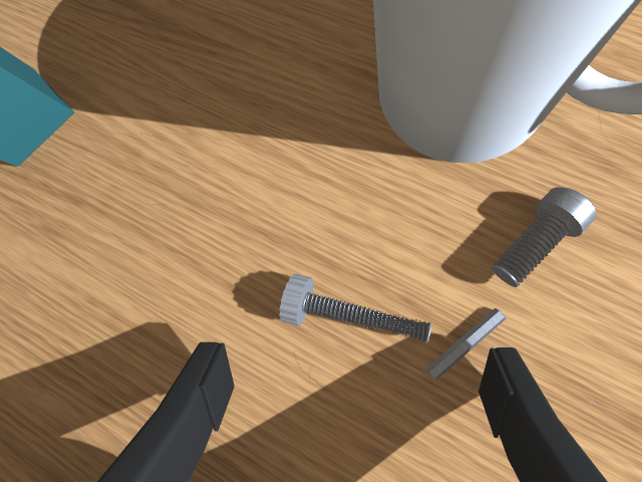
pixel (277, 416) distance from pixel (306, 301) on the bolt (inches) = 1.9
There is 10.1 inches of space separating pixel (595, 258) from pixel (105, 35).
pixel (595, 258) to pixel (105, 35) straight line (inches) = 10.1
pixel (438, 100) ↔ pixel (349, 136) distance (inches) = 2.1
